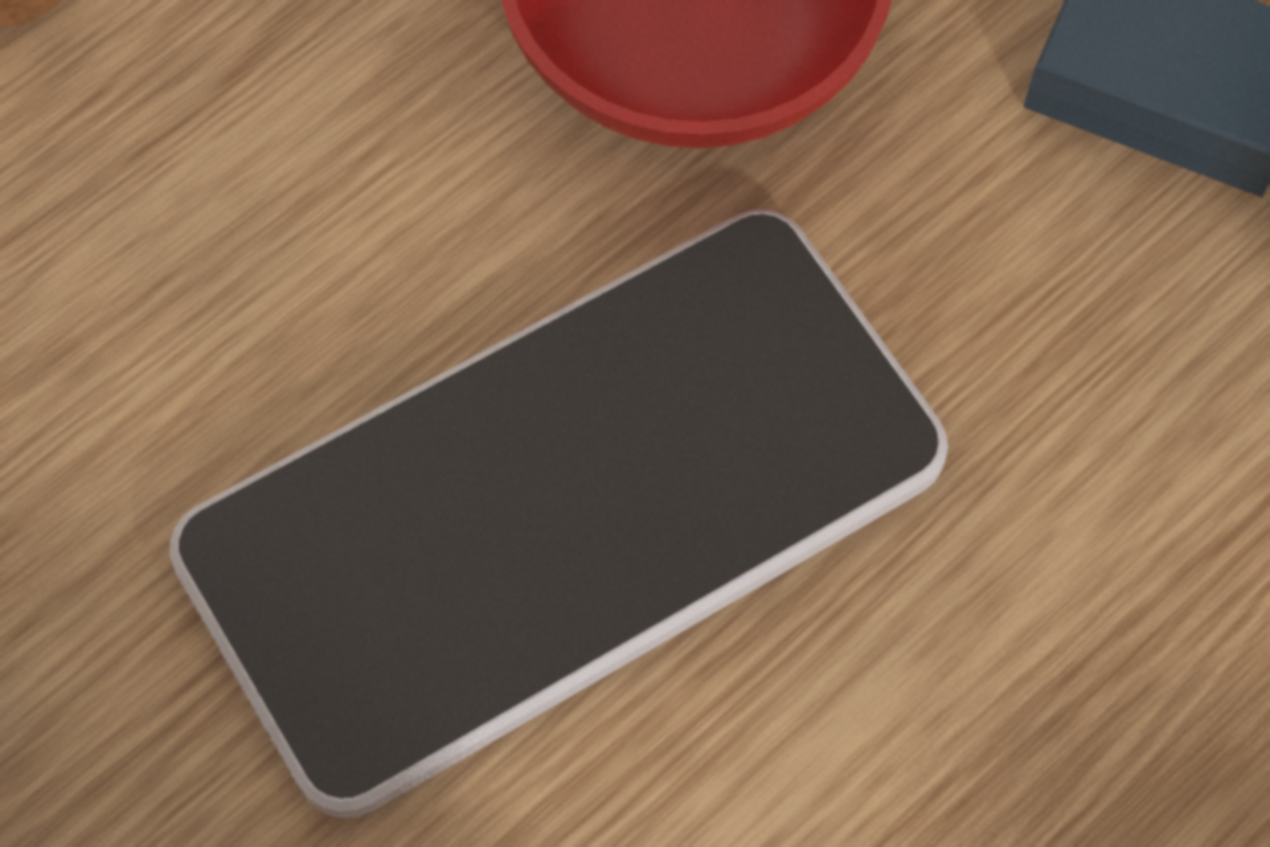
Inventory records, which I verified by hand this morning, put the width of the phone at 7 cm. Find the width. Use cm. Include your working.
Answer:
Actual size = 7.0 cm, as given
Answer: 7.0 cm
